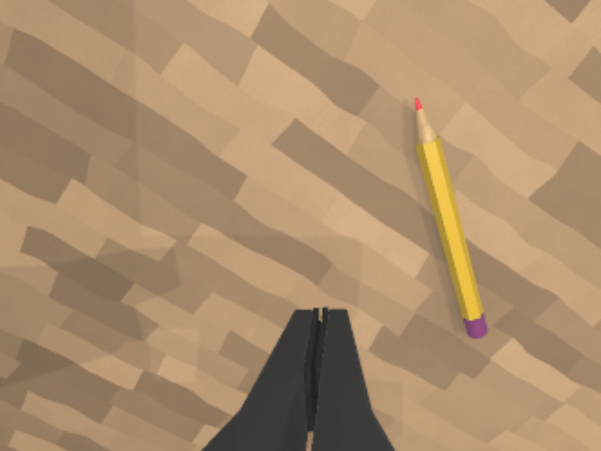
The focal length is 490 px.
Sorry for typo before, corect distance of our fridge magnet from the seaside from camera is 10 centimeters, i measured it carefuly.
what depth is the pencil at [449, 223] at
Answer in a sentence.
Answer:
The pencil at [449, 223] sits 18.3 centimeters from the camera.
